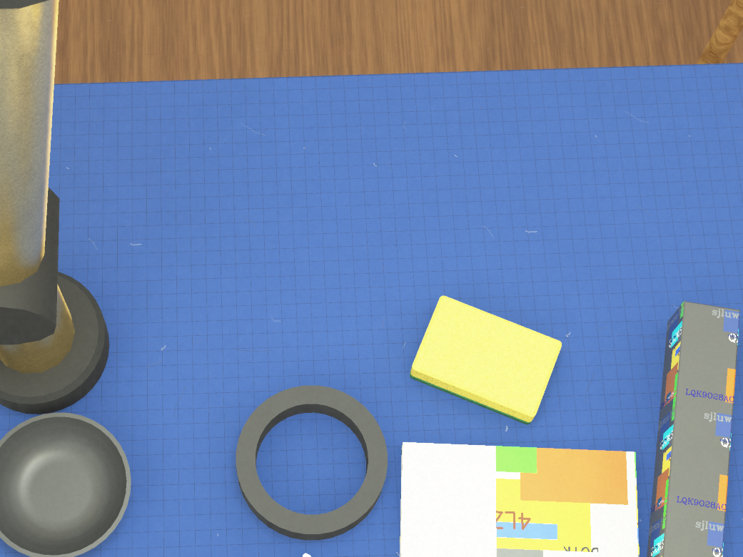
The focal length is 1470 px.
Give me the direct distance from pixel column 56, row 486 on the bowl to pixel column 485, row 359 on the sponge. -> 306 mm or so.
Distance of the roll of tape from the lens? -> Approximately 1001 mm.
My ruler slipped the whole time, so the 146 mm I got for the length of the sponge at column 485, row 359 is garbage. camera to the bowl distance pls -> About 1002 mm from the camera.
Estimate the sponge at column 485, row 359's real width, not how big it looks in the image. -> About 62 mm.
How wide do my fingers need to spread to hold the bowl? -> Close to 99 mm.
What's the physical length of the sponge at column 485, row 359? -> around 89 mm
